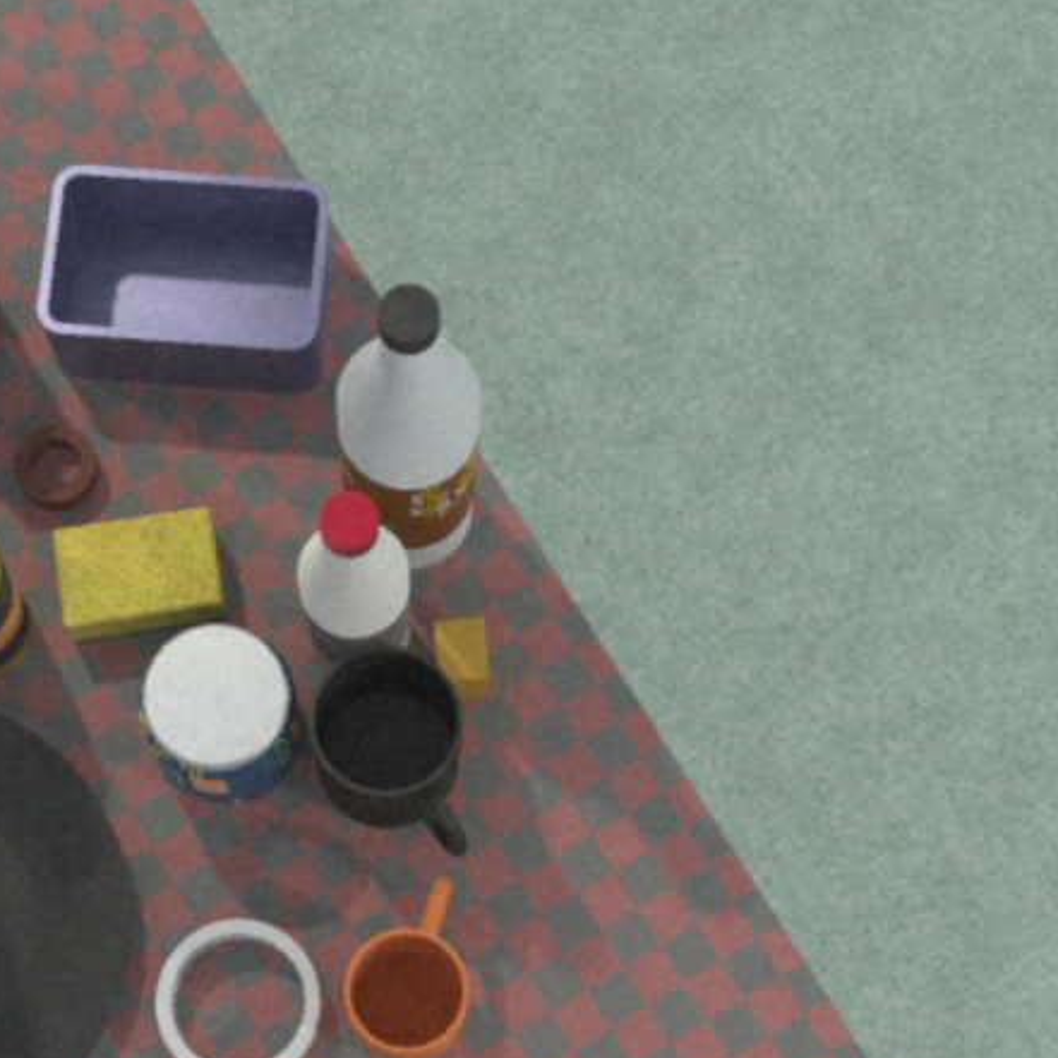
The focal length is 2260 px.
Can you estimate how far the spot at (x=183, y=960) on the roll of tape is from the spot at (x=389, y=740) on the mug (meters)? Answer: 0.18m.
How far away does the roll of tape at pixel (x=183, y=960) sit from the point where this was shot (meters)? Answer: 1.27m.
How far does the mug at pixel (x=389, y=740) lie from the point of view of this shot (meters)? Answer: 1.33m.
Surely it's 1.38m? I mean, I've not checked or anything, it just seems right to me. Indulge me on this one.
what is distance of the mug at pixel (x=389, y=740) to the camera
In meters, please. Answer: 1.33m.
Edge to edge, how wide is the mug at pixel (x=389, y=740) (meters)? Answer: 0.08m.
